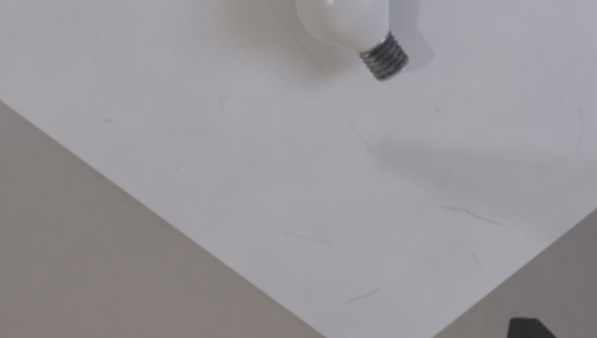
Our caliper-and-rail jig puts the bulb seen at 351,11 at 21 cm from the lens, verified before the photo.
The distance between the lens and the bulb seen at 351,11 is 21 cm.
